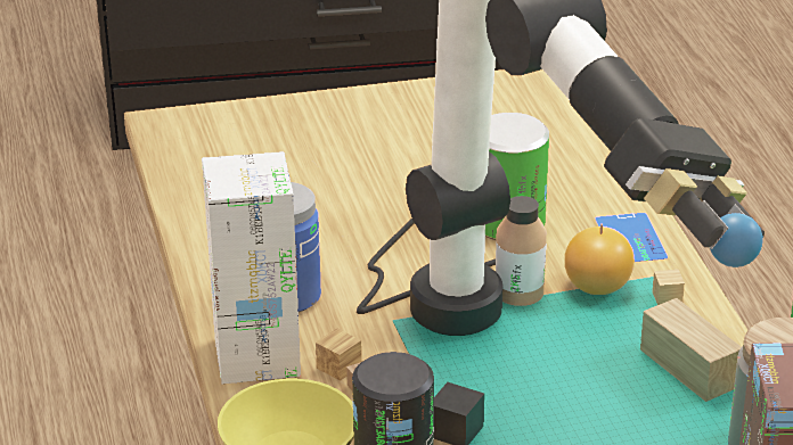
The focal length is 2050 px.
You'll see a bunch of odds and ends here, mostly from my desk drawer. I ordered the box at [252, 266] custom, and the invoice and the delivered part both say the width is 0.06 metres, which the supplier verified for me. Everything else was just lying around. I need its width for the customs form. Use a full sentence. The true width of the box at [252, 266] is 0.06 metres.
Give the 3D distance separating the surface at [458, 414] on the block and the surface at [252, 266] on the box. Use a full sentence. The direct distance between the surface at [458, 414] on the block and the surface at [252, 266] on the box works out to 0.18 metres.
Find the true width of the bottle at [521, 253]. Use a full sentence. The width across the bottle at [521, 253] works out to 0.04 metres.
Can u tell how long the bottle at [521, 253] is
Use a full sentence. The true length of the bottle at [521, 253], not its pixel size, is 0.09 metres.
